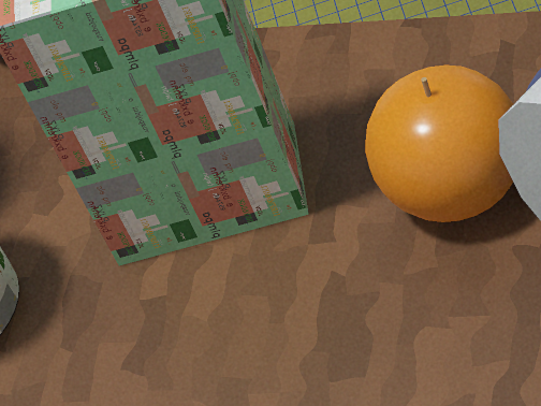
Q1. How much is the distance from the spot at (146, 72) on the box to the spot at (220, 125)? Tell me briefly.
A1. roughly 4.7 cm

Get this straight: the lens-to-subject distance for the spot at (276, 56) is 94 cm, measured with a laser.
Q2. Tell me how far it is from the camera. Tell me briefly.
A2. Based on your figure, 94 cm.

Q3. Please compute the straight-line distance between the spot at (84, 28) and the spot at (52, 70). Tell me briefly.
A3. 2.7 cm

